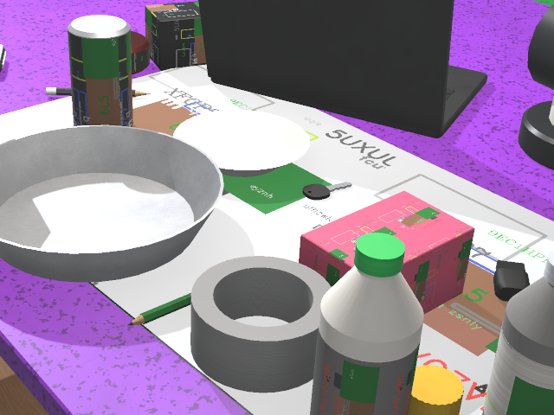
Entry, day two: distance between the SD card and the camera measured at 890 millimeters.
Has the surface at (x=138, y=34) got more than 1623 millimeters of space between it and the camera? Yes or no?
No.
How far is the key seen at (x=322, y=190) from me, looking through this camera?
930 millimeters.
